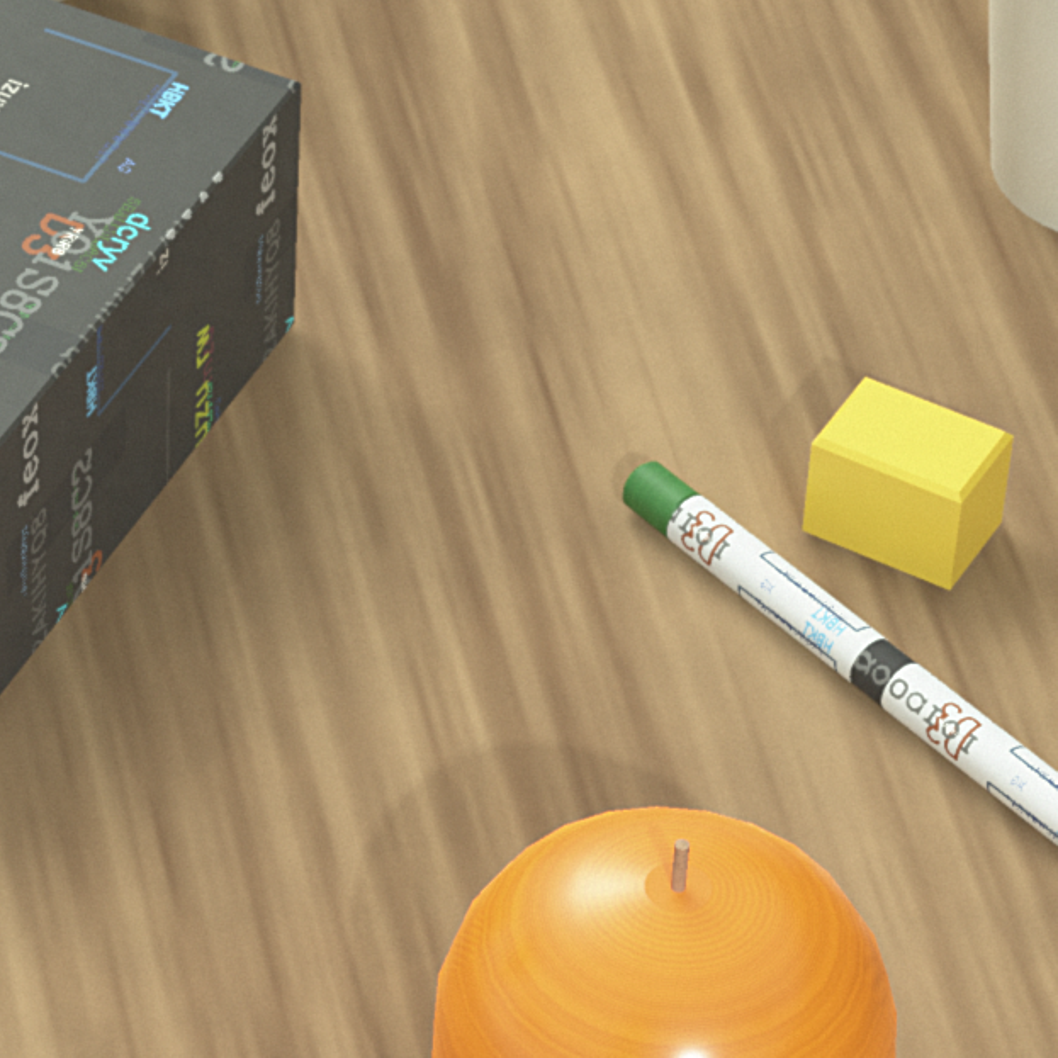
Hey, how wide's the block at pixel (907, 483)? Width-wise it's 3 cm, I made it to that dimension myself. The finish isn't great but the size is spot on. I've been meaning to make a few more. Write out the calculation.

Real size = 3.0 cm (your figure)
Answer: 3.0 cm
